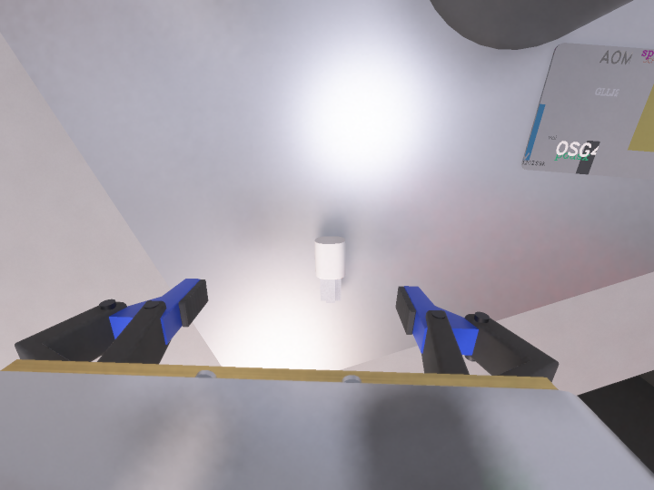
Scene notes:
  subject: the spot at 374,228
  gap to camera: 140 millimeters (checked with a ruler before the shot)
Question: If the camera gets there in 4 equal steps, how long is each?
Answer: That comes to 35 millimeters.

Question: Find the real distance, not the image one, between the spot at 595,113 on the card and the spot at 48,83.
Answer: A straight line from the spot at 595,113 on the card to the spot at 48,83 would be 240 millimeters long.

